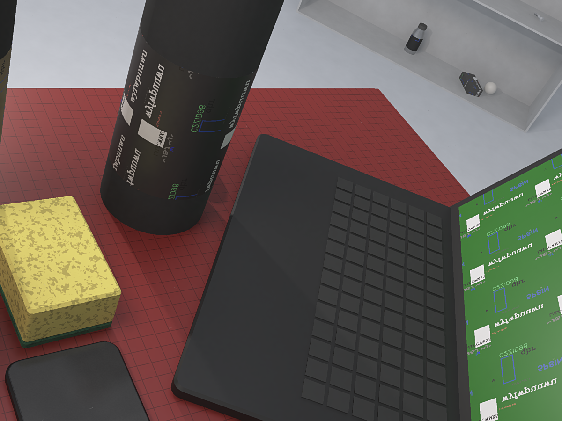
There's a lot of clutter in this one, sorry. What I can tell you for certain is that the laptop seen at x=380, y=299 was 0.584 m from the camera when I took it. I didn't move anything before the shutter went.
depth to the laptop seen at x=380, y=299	0.584 m
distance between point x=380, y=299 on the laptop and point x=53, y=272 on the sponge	0.264 m
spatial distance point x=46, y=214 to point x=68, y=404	0.135 m
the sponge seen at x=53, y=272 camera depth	0.456 m
